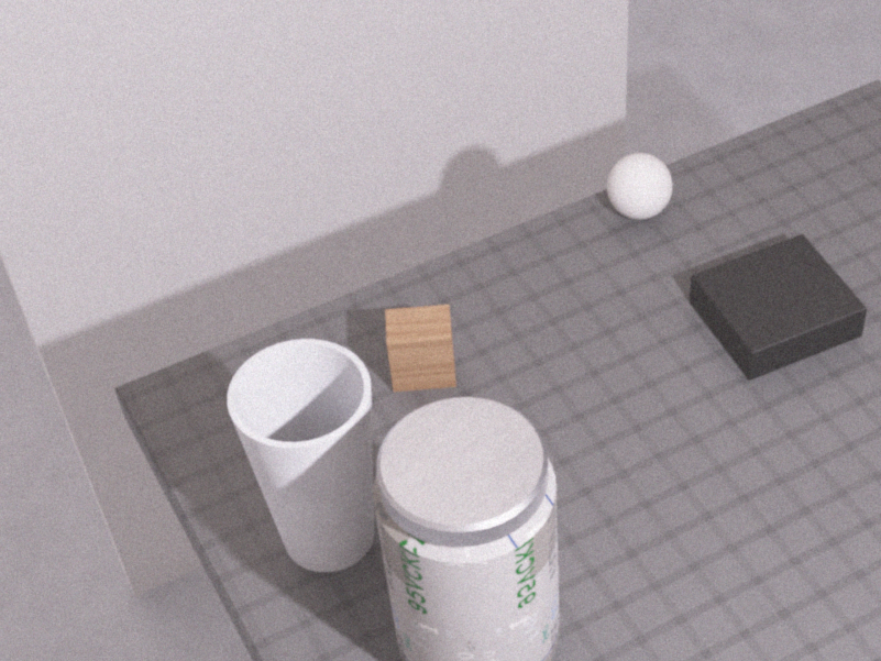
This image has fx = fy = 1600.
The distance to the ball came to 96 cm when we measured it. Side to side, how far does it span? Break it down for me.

Distance from the camera = 96.0 cm (from the question)
Edges: (607, 186), (671, 186)
Apparent size = 671 - 607 = 64 px
True size = distance from the camera * apparent size / focal length = 96.0 * 64 / 1600 = 3.8 cm
